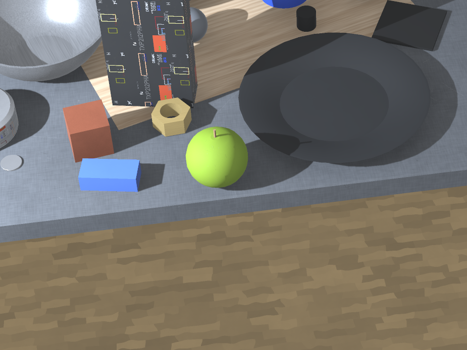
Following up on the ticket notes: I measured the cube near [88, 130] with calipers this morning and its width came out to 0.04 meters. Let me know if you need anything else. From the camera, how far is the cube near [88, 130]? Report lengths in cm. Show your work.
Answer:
Real size = 4.0 cm (your figure)
Opposite edges: (68, 135), (109, 126)
Size in the image = sqrt((109 - 68)**2 + (135 - 126)**2) = 42 px
Focal length ~ 1330 px
Depth = focal length * real size / size in the image = 1330 * 4.0 / 42 = 126.7 cm
